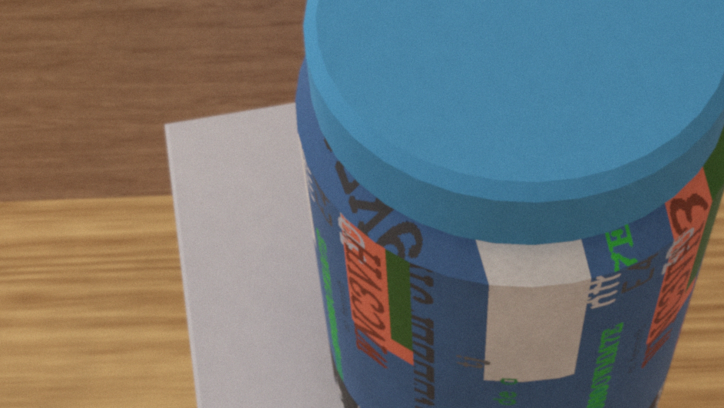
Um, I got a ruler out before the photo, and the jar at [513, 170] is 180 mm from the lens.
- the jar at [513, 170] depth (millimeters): 180
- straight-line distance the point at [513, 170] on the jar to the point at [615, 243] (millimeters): 23
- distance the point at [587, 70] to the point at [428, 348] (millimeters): 54
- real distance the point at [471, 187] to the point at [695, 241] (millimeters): 45
